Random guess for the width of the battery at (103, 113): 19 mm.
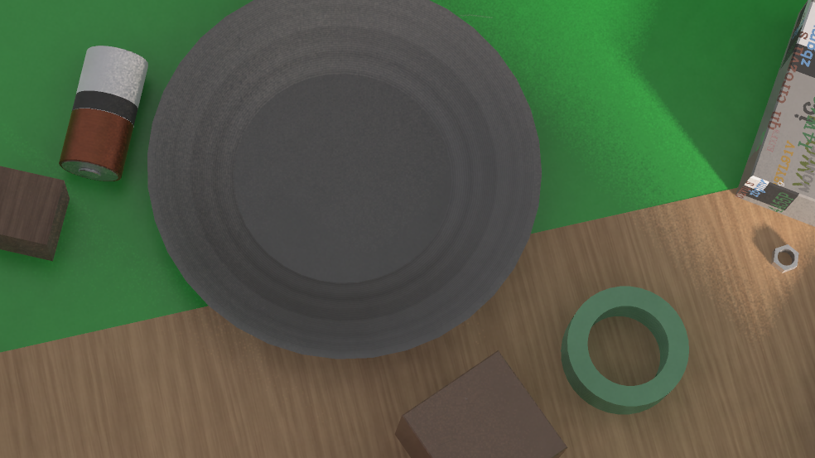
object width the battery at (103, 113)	25 mm
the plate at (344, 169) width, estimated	158 mm
